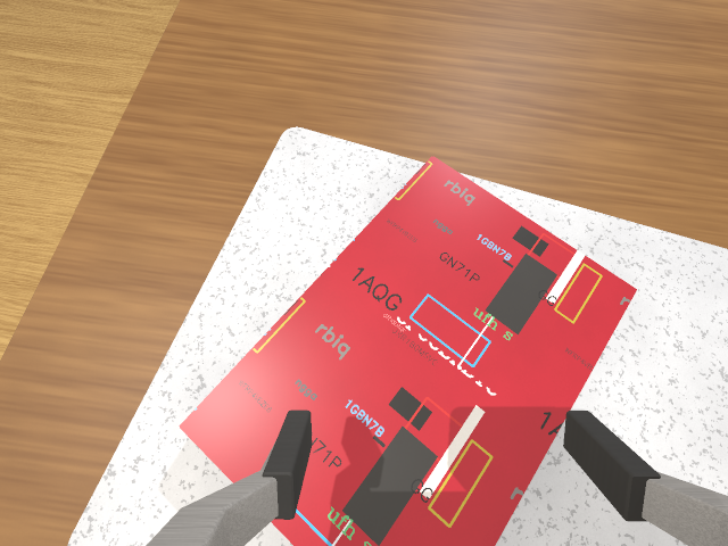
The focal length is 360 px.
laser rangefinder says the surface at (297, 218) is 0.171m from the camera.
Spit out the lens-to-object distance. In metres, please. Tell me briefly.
Measured from the camera, the surface at (297, 218) is 0.171m away.
